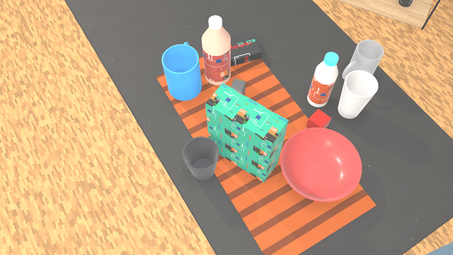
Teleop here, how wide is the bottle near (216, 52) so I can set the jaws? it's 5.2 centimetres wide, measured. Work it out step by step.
Physical size = 5.2 cm, as given
So the width is 5.2 cm.
